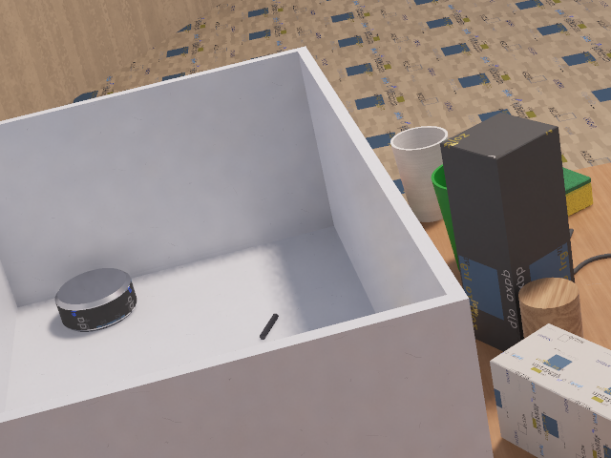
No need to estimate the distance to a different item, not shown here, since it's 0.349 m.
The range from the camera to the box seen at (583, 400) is 0.829 m.
